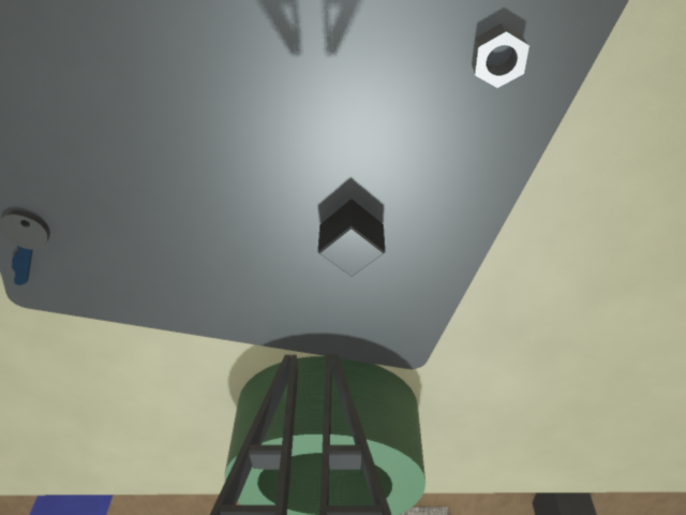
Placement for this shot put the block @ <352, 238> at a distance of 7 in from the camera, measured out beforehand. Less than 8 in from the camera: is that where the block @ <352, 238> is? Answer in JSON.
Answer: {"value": true}
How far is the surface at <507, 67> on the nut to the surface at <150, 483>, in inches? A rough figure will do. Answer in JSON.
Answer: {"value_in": 12}
